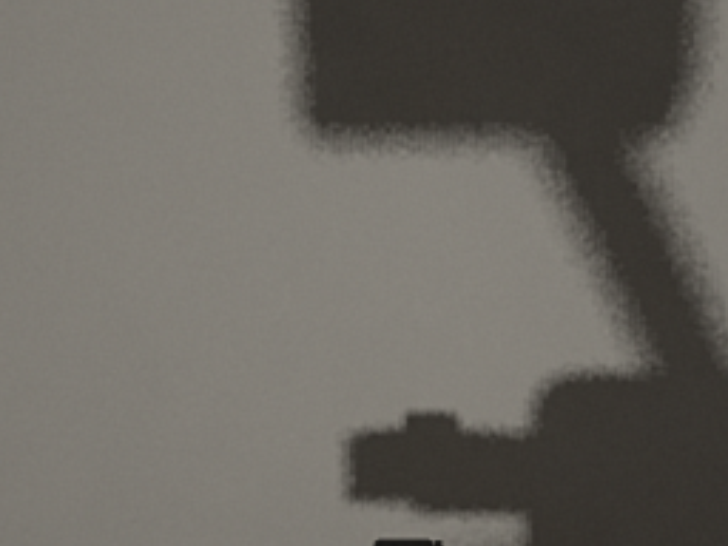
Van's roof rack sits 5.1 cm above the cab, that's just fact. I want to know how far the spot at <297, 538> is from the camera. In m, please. I'd estimate 0.189 metres.
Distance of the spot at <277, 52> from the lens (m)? Approximately 0.155 metres.
